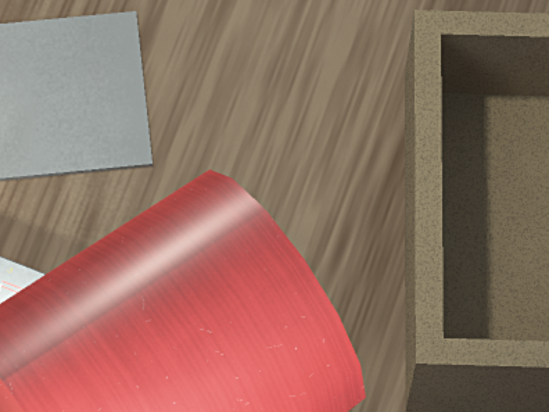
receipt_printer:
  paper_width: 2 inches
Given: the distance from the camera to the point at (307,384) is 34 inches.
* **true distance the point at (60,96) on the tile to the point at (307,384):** 24.2 inches
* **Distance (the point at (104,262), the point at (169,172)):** 22.7 inches
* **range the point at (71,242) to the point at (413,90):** 7.9 inches
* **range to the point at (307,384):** 34 inches
